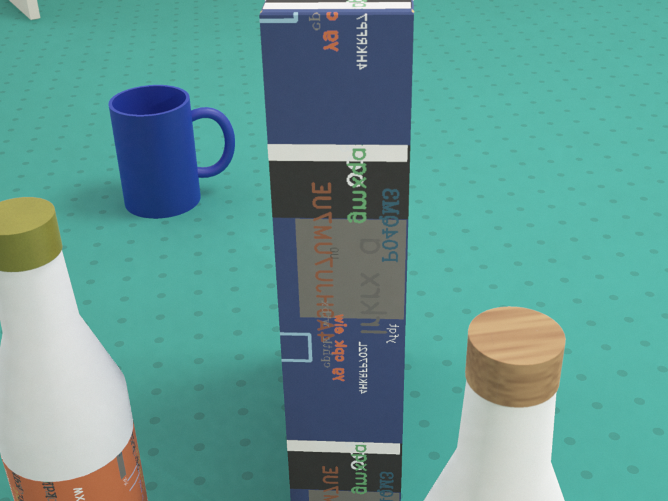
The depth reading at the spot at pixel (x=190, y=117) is 0.799 metres.
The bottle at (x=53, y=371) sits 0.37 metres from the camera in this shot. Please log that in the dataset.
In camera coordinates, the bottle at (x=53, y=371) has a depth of 0.37 metres.
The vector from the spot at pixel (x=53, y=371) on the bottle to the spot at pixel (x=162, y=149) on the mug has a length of 0.423 metres.
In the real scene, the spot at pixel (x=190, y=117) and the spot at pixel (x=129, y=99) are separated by 0.063 metres, point to point.
